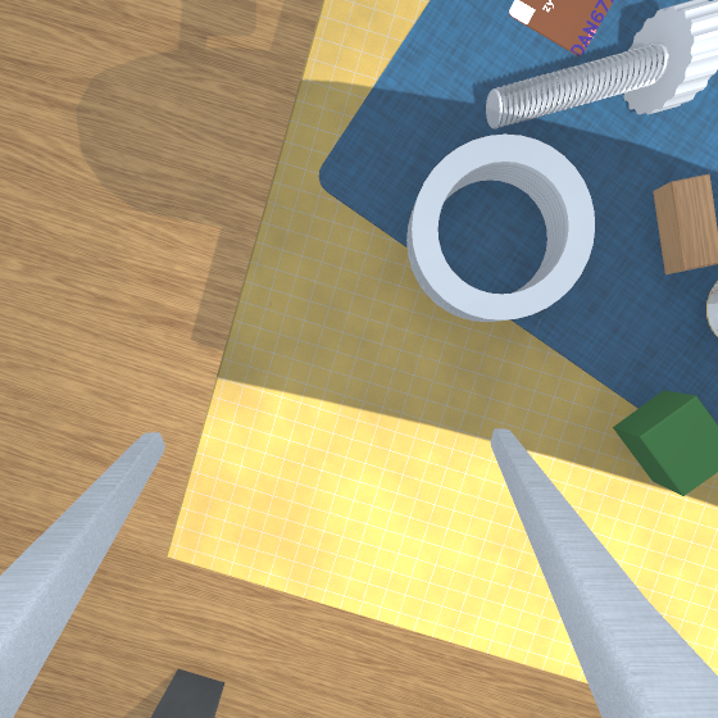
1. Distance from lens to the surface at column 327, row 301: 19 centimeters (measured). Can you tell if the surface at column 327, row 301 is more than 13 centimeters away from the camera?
yep
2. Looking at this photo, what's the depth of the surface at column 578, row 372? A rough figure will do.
19 centimeters
